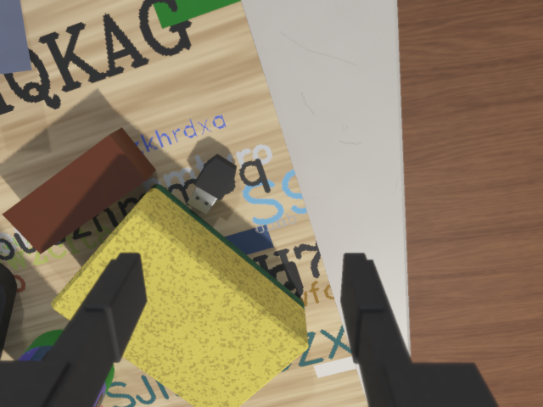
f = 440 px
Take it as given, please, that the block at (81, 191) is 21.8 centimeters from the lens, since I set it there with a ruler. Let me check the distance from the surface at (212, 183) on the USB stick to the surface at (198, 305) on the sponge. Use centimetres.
6.1

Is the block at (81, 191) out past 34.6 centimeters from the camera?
No.

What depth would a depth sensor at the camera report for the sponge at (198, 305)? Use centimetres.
21.5

